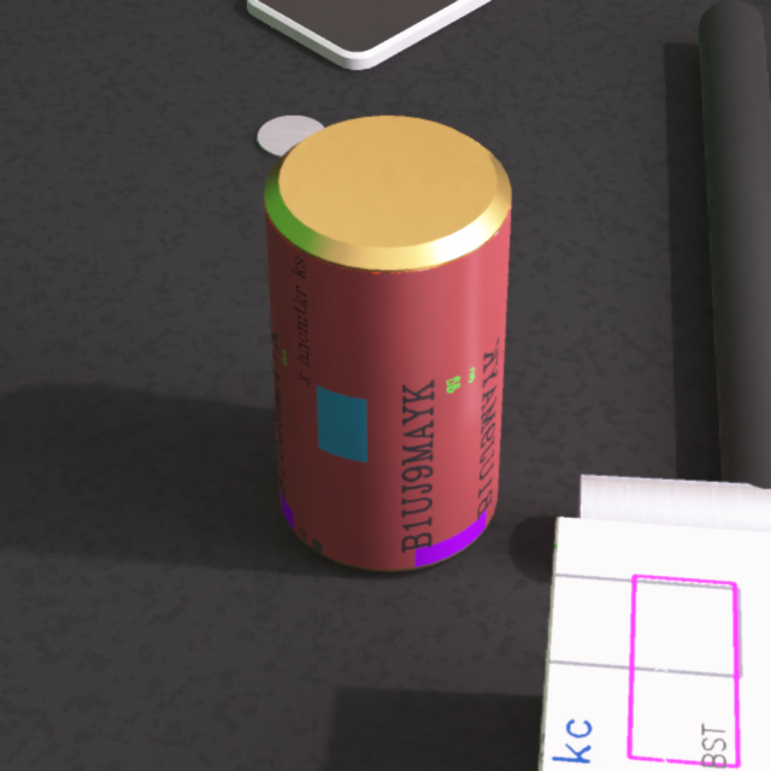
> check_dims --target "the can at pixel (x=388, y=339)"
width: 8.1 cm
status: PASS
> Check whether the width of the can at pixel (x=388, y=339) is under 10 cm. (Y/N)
Y
